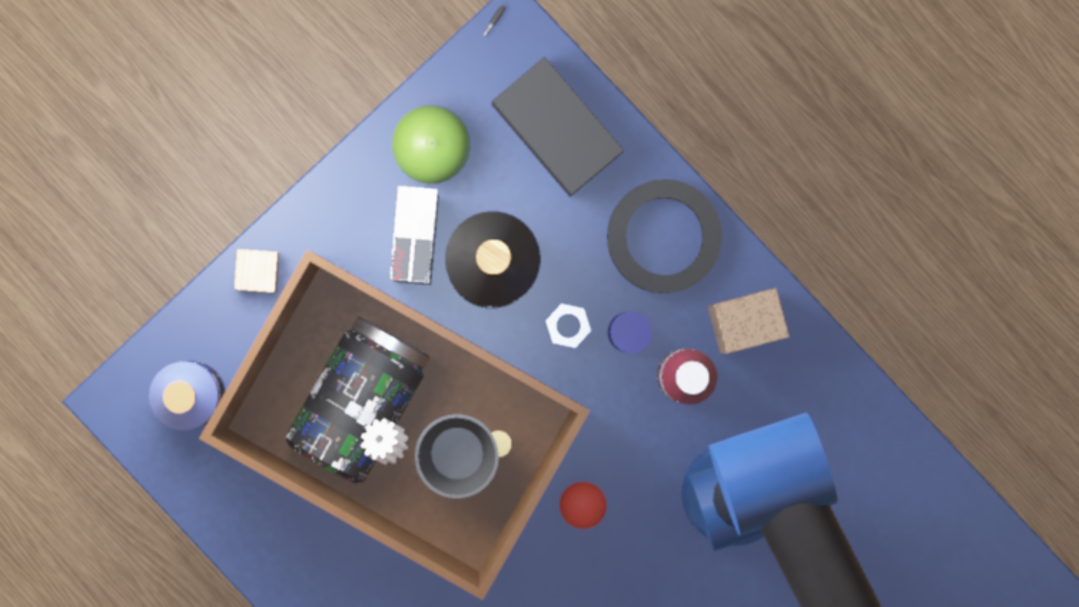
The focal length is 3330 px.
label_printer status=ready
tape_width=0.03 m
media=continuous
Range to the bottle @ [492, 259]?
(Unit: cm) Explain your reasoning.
Actual size ≈ 8.8 cm
Edges: (457, 293), (525, 225)
Apparent size = √((525 - 457)² + (293 - 225)²) = 96 px
Distance from the camera = focal length × actual size / apparent size = 3330 × 8.8 / 96 = 305.3 cm
